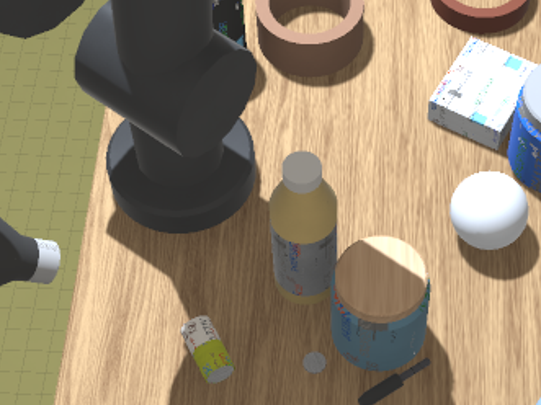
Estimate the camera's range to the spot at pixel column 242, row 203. 118 cm
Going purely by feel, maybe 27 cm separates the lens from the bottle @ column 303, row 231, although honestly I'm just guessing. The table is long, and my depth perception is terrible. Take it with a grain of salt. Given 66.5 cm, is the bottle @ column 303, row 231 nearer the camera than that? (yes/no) no
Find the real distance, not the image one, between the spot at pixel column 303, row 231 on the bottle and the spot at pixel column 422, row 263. 9.6 cm
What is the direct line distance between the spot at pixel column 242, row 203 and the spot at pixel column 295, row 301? 10.7 cm
